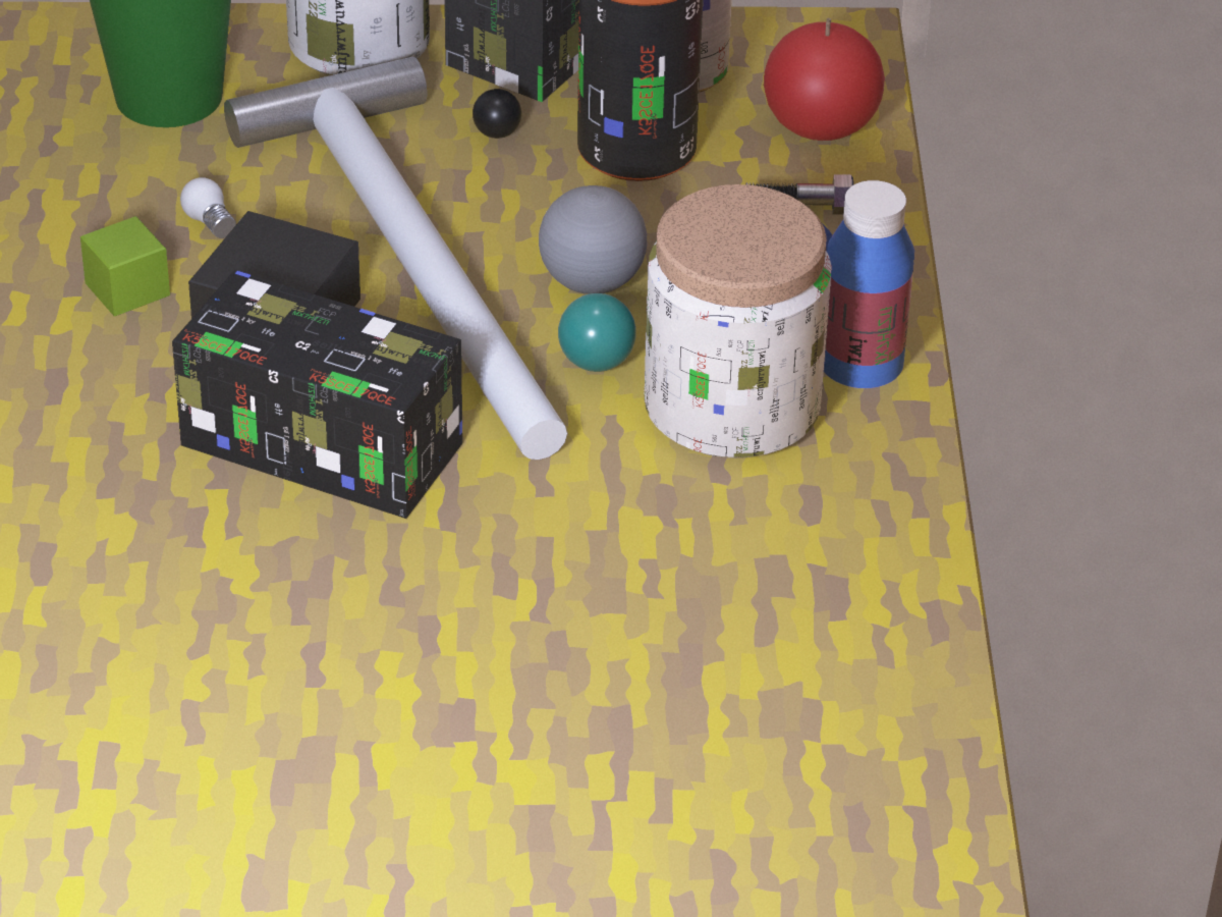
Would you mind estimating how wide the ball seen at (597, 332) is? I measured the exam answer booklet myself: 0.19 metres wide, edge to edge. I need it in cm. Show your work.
Depth ≈ 169.6 cm
Edge pixels: (558, 332), (635, 332)
Size in pixels = 635 - 558 = 77 px
Focal length ≈ 3360 px
Real size = depth * size in pixels / focal length = 169.6 * 77 / 3360 = 3.9 cm
